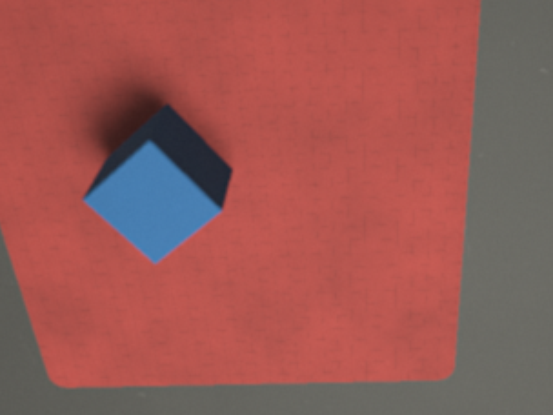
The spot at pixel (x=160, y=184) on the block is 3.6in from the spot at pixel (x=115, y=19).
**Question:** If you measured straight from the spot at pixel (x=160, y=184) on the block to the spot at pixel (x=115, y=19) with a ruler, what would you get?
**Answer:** 3.6in.

